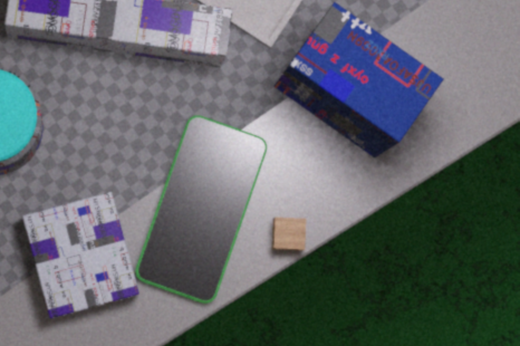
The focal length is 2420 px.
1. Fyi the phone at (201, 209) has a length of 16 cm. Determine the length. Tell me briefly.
The answer is 16 cm.
